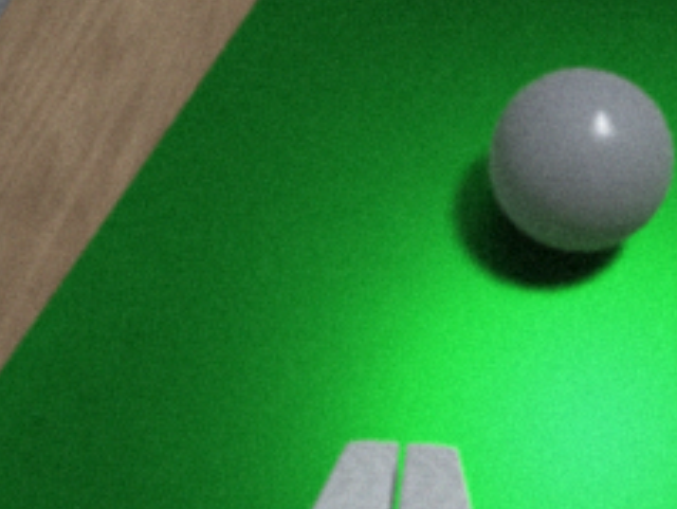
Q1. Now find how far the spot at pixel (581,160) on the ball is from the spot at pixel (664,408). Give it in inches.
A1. 3.2

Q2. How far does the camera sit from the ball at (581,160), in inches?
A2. 8.7

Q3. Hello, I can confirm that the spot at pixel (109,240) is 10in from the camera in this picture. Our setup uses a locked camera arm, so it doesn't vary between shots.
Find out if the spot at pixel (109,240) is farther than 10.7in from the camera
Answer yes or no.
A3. no

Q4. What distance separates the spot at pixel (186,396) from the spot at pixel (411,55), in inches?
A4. 5.2

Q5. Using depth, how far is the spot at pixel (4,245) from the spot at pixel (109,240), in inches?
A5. 1.2

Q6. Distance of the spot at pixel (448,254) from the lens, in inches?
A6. 9.7

